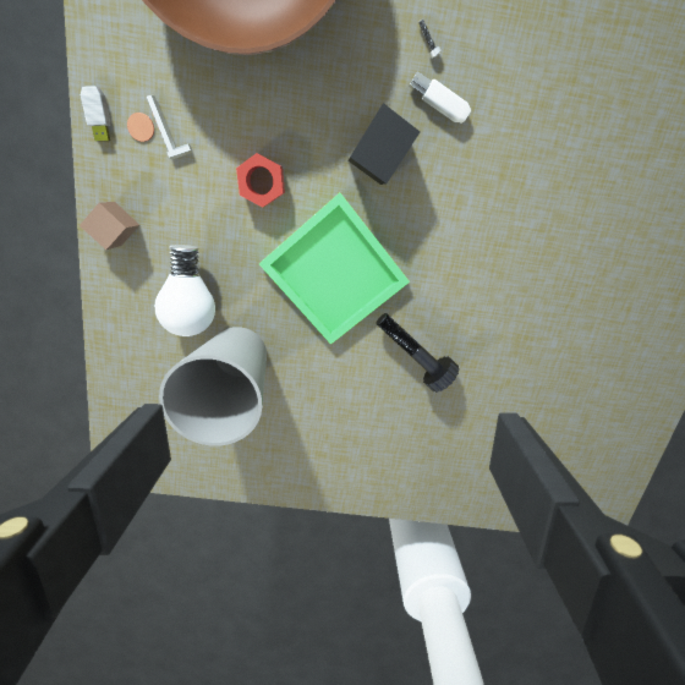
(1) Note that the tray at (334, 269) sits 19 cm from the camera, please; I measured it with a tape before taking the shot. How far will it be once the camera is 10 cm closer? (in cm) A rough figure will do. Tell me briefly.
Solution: Going by the figure you gave, it's 9 cm.
